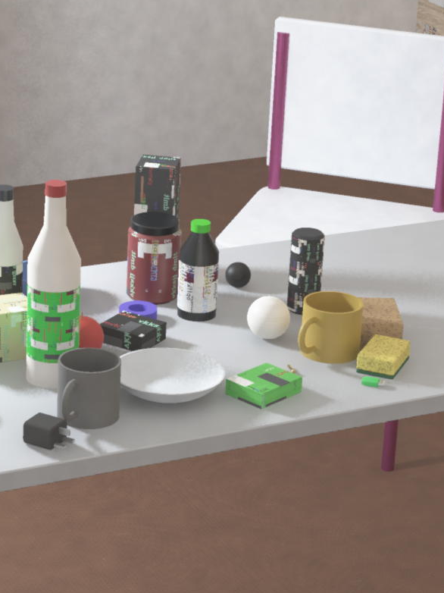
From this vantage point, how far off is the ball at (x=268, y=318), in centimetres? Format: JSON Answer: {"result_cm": 302}
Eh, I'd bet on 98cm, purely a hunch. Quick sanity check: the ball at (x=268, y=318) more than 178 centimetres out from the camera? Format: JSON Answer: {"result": true}
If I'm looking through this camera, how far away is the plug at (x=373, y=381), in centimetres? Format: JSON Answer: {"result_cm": 291}
